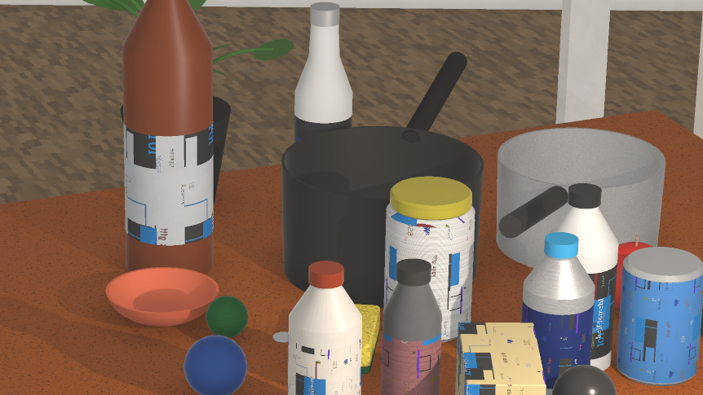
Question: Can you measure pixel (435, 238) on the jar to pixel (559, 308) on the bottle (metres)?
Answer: About 0.16 m, straight-line.

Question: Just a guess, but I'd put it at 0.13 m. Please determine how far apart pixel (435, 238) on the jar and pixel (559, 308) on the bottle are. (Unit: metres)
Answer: The distance is about 0.16 m.

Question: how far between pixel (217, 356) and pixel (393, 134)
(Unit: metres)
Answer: Just about 0.44 m.

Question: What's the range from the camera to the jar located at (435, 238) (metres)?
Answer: Around 2.33 m.

